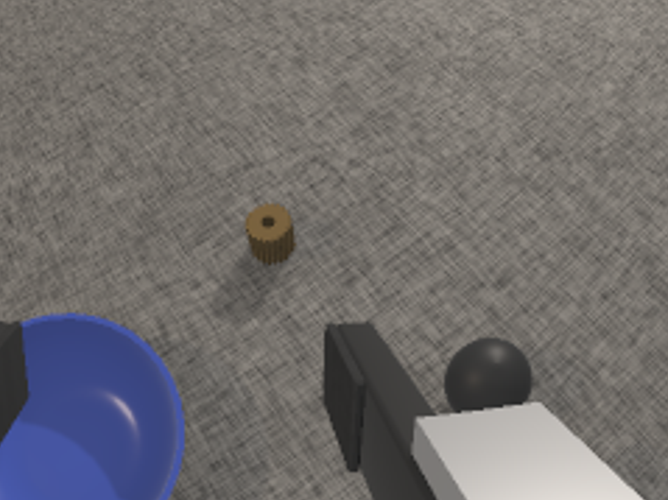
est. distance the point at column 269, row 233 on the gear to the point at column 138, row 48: 8.4 in.
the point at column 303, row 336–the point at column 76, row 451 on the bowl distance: 4.9 in.
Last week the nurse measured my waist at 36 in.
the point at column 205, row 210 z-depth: 14.1 in.
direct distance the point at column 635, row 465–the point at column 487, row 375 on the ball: 3.7 in.
